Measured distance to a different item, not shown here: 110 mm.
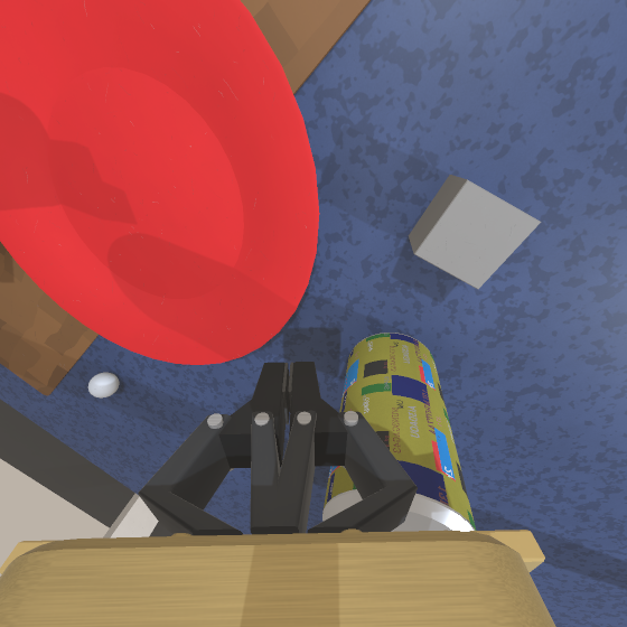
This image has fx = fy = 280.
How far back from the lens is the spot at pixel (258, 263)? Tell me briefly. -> The z-distance from the camera to the spot at pixel (258, 263) is 193 mm.
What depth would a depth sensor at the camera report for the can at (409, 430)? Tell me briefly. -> The z-distance from the camera to the can at (409, 430) is 132 mm.
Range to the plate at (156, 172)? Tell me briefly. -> Seen from the camera, the plate at (156, 172) lies at a depth of 182 mm.
